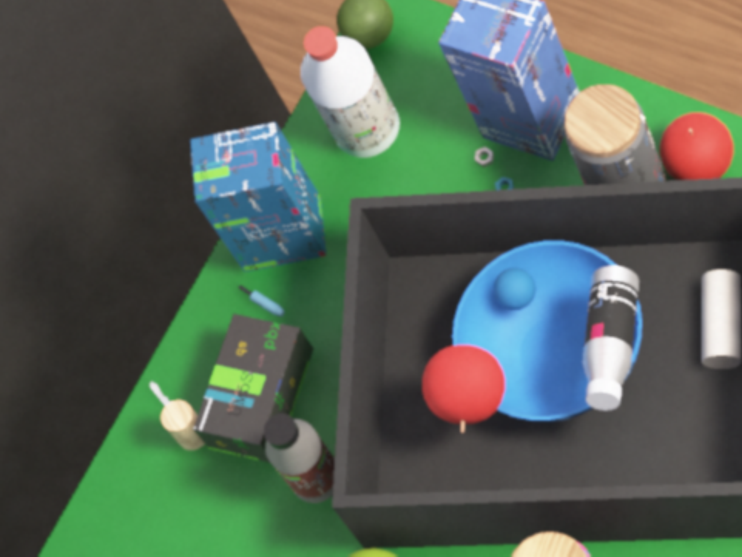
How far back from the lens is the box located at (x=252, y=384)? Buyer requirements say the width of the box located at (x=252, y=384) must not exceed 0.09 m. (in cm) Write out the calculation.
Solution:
True size ≈ 8.1 cm
Endpoints: (213, 374), (295, 402)
Size in the image = √((295 − 213)² + (402 − 374)²) = 87 px
Focal length ≈ 2970 px
Depth = focal length × true size ÷ size in the image = 2970 × 8.1 ÷ 87 = 276.5 cm
